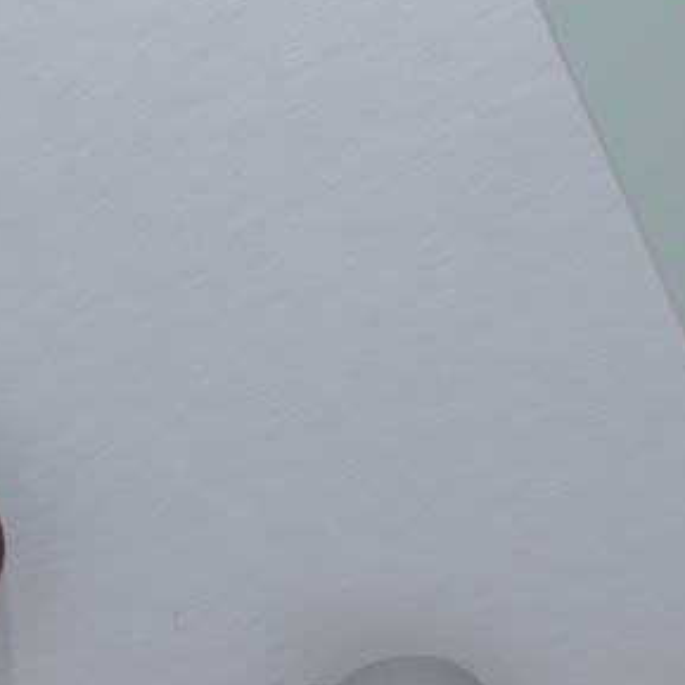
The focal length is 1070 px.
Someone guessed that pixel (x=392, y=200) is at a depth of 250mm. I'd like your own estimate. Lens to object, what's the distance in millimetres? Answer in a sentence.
The camera is separated from pixel (x=392, y=200) by 320 mm.
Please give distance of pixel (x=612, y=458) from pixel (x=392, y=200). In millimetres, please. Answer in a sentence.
The straight-line distance between pixel (x=612, y=458) and pixel (x=392, y=200) is 118 mm.
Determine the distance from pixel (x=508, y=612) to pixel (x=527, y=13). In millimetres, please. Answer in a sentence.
Going straight from pixel (x=508, y=612) to pixel (x=527, y=13) covers 206 mm.
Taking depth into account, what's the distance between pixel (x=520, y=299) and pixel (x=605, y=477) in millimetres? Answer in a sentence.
Measured point to point, pixel (x=520, y=299) and pixel (x=605, y=477) are 73 mm apart.
